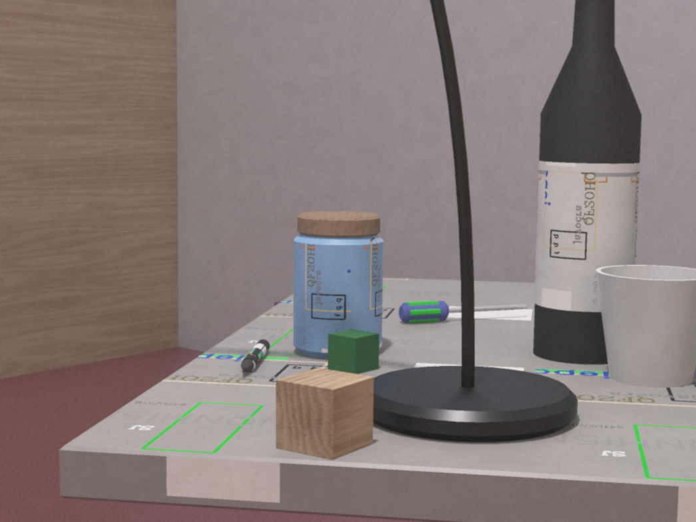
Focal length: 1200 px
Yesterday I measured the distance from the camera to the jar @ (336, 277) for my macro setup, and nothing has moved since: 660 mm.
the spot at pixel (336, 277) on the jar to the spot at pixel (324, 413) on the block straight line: 191 mm
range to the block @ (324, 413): 476 mm
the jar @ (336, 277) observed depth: 660 mm
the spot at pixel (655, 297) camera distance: 595 mm
